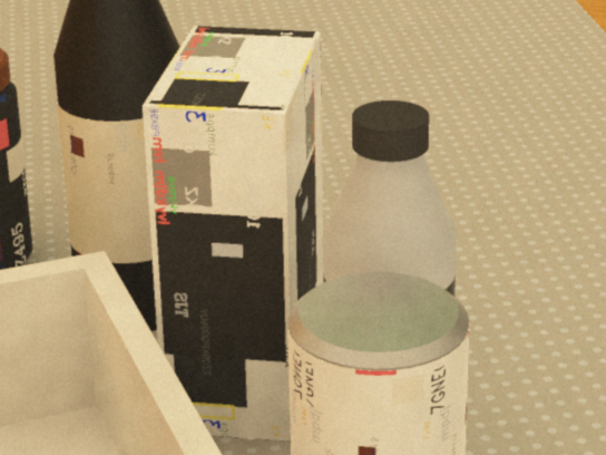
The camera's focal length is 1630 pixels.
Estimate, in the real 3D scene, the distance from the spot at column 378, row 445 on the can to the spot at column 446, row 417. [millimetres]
27 mm

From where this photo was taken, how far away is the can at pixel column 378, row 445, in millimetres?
577 mm

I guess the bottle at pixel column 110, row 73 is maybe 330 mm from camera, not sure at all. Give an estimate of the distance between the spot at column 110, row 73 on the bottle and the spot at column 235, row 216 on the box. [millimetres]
115 mm

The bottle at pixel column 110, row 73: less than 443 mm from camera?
No

